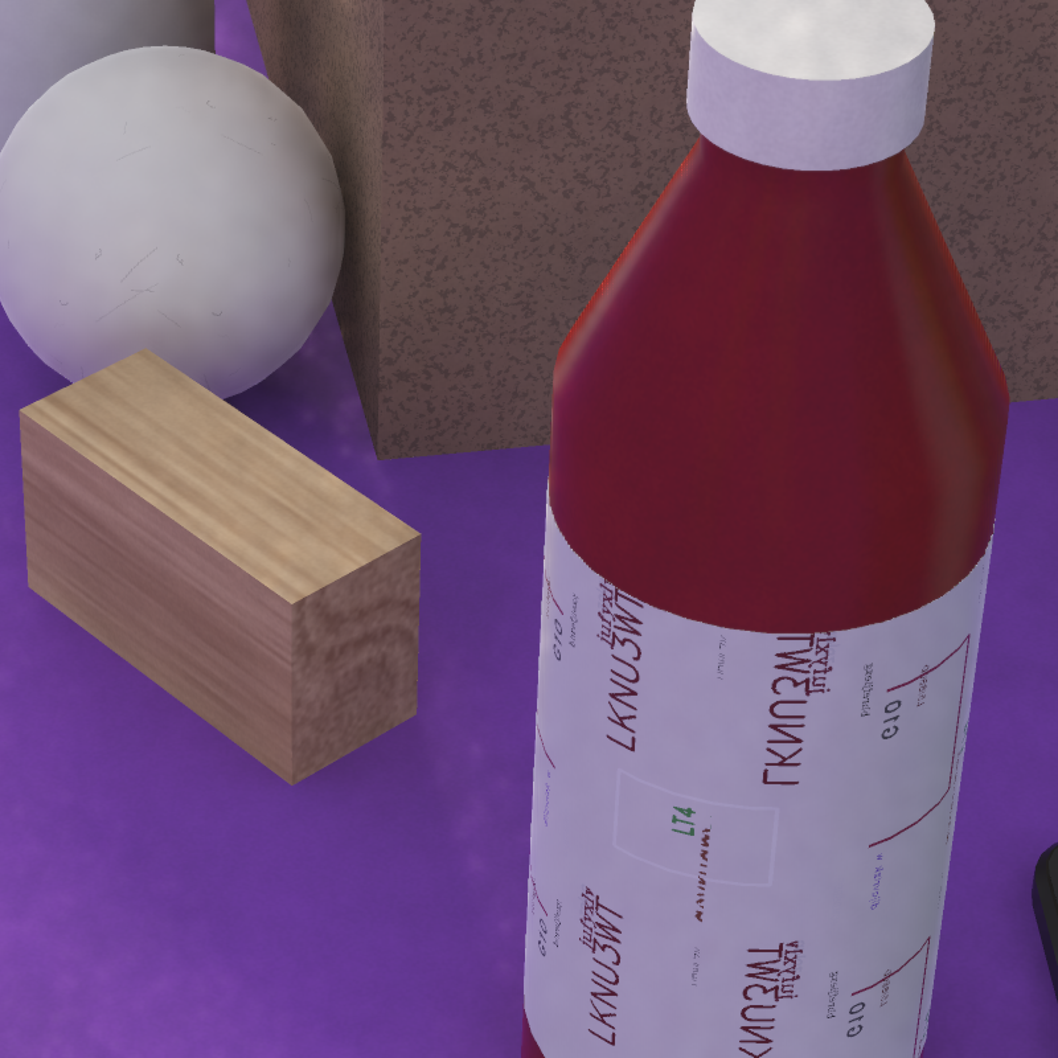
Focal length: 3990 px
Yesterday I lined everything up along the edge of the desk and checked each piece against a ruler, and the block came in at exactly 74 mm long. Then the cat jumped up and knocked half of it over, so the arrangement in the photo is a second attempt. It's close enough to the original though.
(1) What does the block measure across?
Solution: 43 mm.
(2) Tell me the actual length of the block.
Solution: 74 mm.
